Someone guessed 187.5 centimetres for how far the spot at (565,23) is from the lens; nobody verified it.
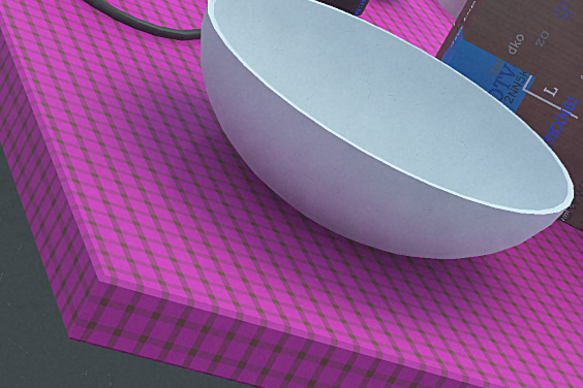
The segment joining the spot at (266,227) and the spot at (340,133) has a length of 13.5 centimetres.
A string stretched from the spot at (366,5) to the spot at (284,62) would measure 24.3 centimetres.
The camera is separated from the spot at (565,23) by 102.8 centimetres.
